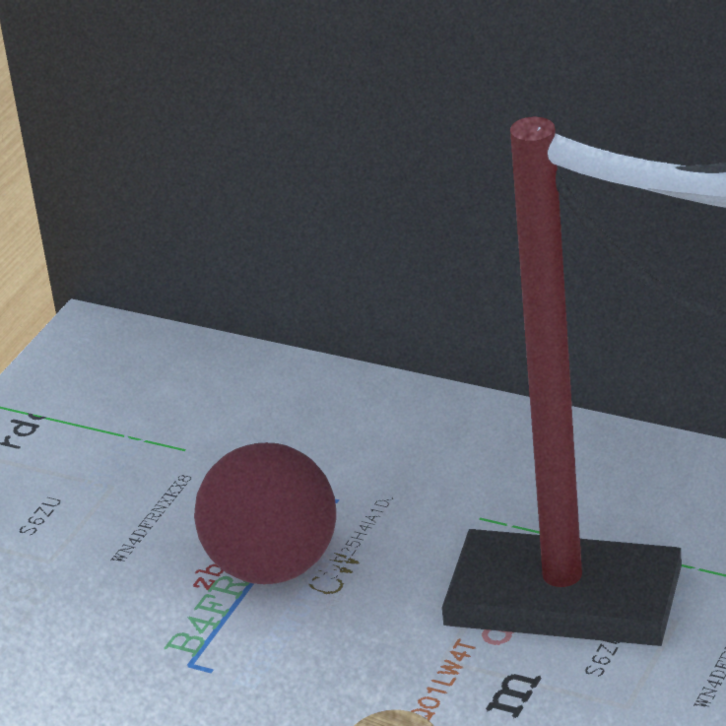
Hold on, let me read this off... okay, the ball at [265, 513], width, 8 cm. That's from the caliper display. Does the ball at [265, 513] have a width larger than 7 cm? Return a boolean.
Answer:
true
